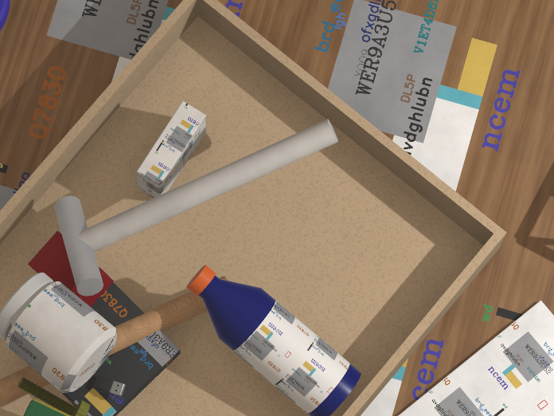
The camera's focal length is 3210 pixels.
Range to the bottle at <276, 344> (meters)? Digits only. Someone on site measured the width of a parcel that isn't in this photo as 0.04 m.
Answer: 3.15
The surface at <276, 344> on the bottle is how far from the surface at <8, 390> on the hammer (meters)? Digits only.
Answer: 0.27
